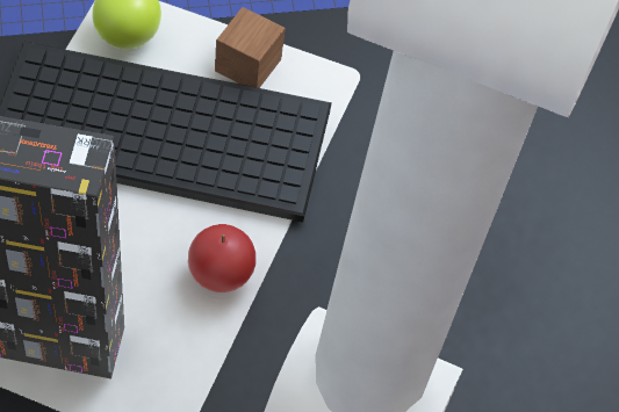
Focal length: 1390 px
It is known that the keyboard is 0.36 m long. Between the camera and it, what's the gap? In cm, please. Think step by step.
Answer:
Actual size = 36.0 cm (from the question)
Endpoints: (2, 96), (317, 162)
Size in pixels = √((317 − 2)² + (162 − 96)²) = 322 px
Distance = focal length × actual size ÷ size in pixels = 1390 × 36.0 ÷ 322 = 155.4 cm
